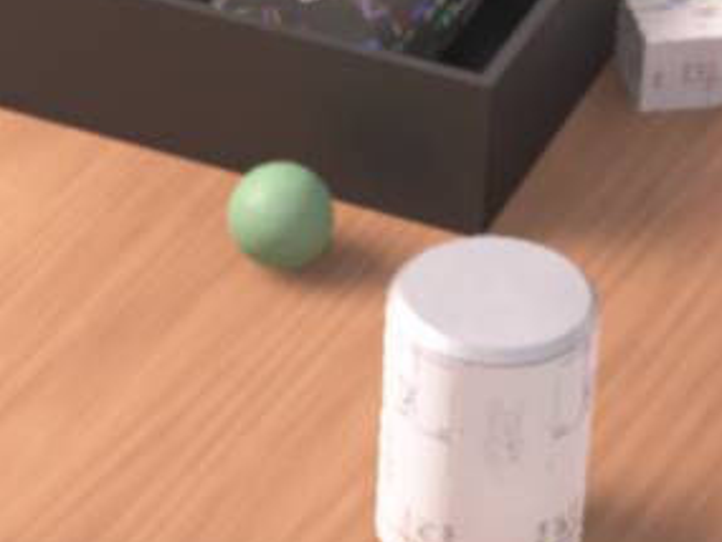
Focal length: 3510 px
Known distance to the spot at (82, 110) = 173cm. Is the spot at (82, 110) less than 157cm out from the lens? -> no
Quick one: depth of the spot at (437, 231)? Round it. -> 168cm
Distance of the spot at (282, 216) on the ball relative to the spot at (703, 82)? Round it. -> 27cm
